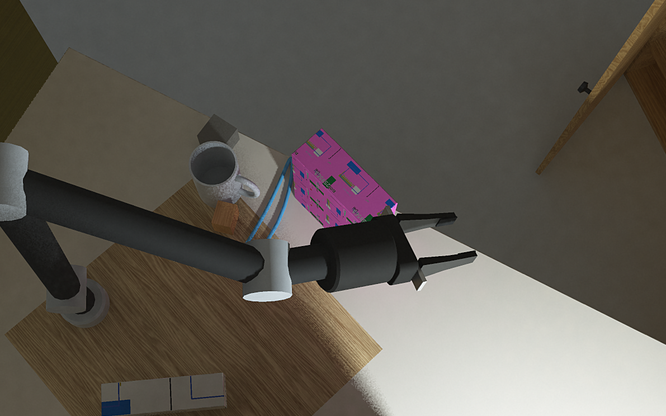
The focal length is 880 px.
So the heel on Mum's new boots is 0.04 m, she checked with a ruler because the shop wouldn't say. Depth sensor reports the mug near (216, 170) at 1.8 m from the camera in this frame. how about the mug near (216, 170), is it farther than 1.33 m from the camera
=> Yes.
